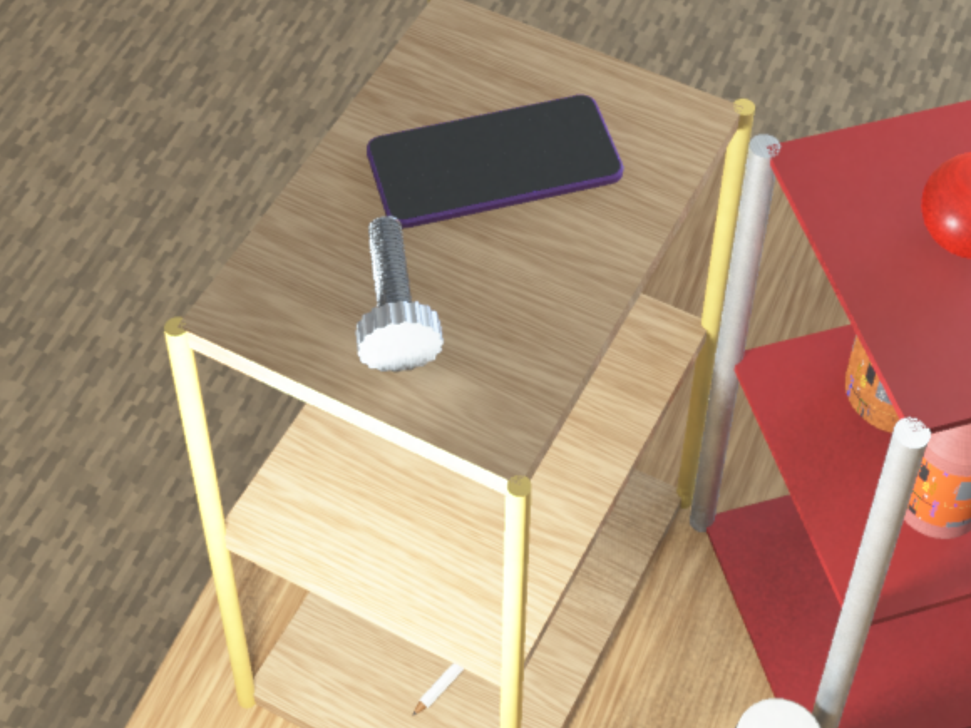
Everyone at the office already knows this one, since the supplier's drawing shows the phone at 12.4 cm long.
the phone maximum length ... 12.4 cm
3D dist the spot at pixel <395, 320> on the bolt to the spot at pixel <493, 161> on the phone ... 13.5 cm
